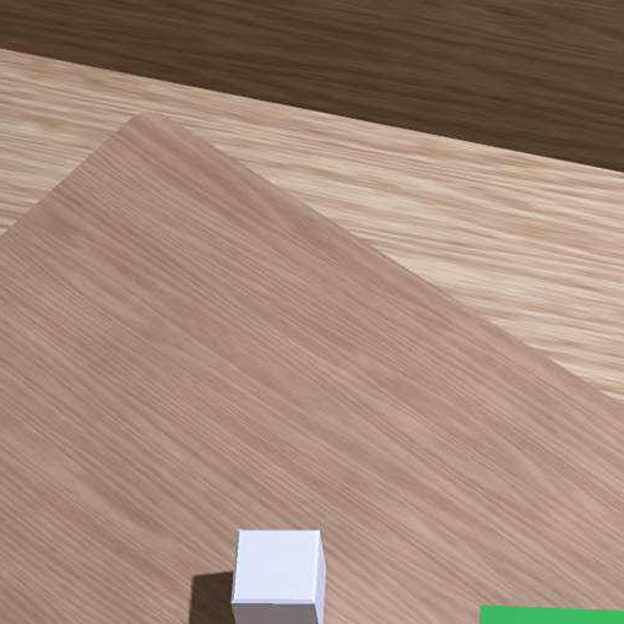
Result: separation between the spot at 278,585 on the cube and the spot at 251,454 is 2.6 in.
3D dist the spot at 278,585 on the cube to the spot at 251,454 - 2.6 in.
